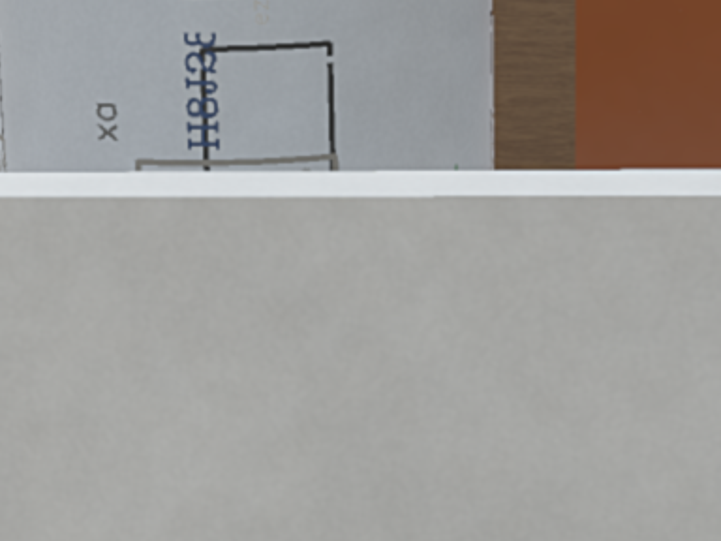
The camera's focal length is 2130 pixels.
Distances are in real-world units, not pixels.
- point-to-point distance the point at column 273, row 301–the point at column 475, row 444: 0.9 inches
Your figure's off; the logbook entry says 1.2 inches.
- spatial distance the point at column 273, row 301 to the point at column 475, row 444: 1.2 inches
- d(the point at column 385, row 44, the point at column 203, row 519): 5 inches
